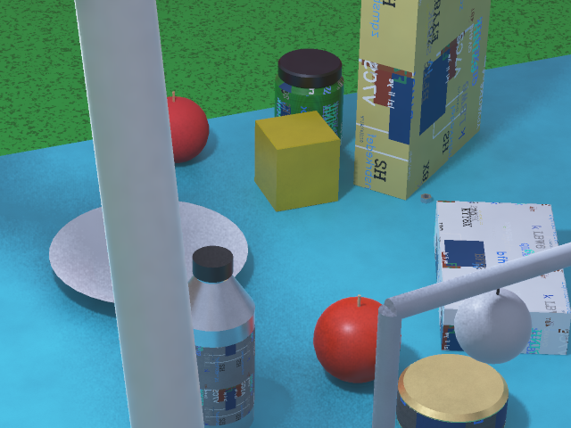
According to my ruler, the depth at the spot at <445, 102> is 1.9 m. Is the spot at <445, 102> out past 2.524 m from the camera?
nope
